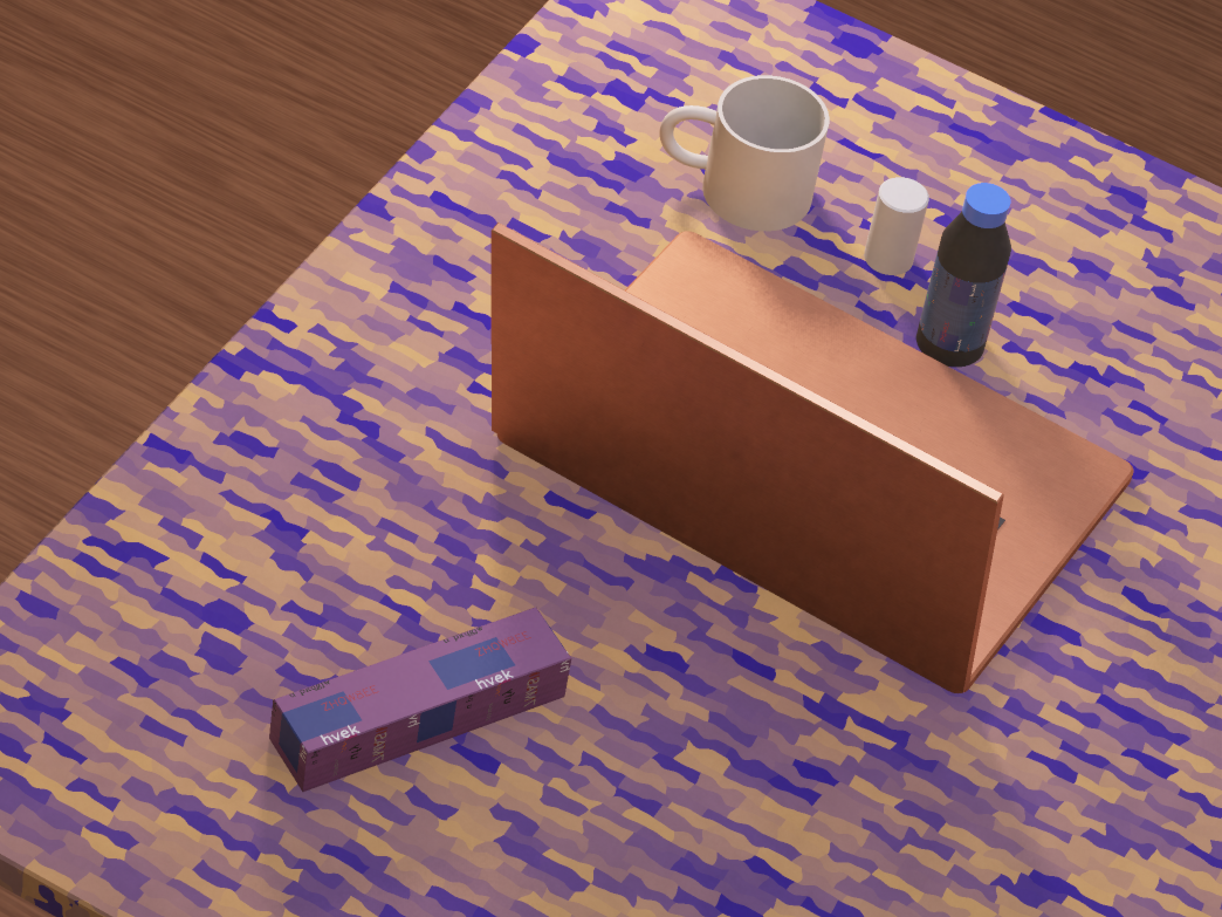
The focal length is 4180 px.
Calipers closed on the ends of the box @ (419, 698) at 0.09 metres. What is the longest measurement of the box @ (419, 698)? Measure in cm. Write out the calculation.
Real size ≈ 9.0 cm, as given
There's nothing to calculate: the length is 9.0 cm.
